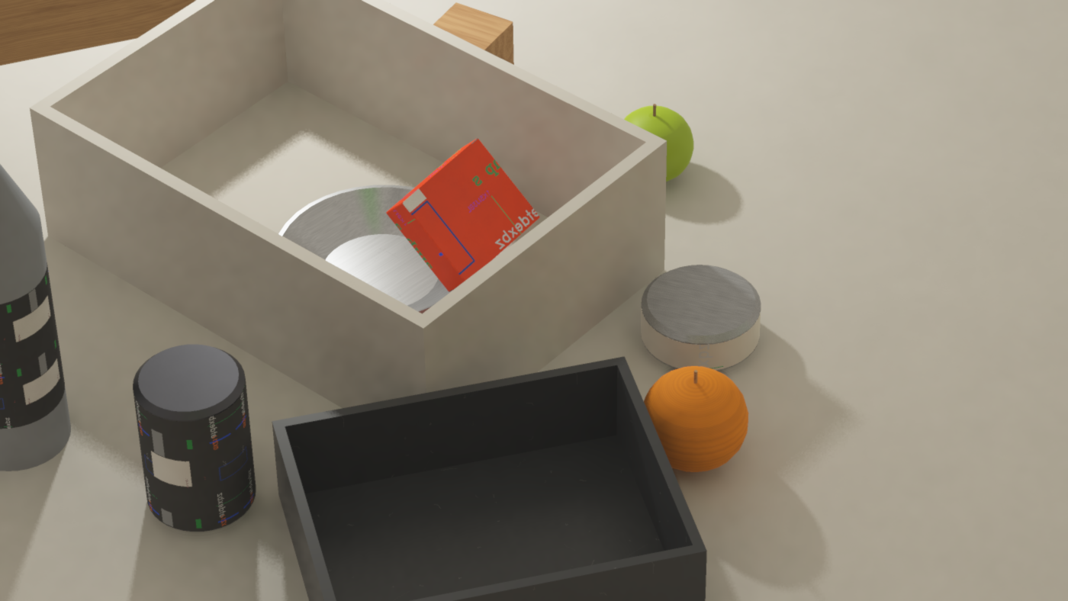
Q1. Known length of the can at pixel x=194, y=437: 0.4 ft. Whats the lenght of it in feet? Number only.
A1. 0.4

